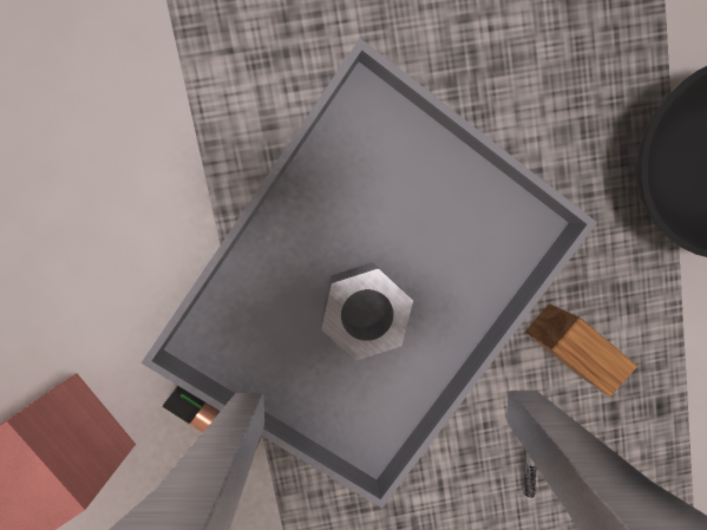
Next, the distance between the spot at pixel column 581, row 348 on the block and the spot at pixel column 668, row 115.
12.2 centimeters
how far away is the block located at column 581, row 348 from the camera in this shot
19.3 centimeters
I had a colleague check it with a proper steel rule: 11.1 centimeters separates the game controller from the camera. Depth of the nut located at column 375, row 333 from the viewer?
19.6 centimeters
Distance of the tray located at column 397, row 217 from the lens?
20.2 centimeters
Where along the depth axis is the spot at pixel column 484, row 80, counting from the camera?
19.8 centimeters
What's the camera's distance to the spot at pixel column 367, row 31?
19 centimeters
